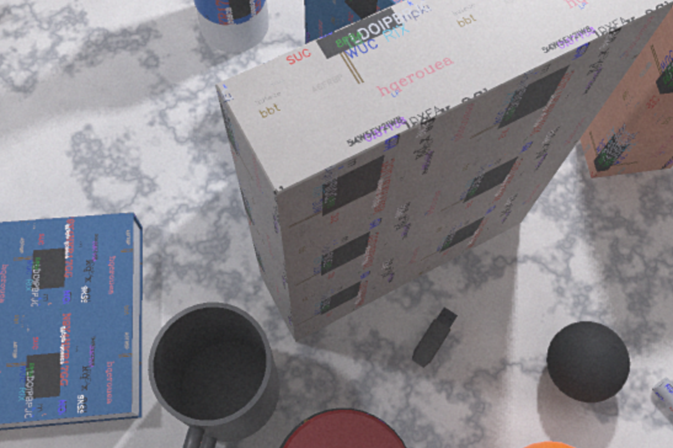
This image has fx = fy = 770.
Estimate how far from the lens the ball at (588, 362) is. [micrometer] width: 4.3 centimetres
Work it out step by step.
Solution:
Real size = 4.3 cm, as given
Endpoints: (546, 361), (629, 361)
Apparent size = 629 − 546 = 83 px
Distance = focal length × real size ÷ apparent size = 770 × 4.3 ÷ 83 = 39.9 cm
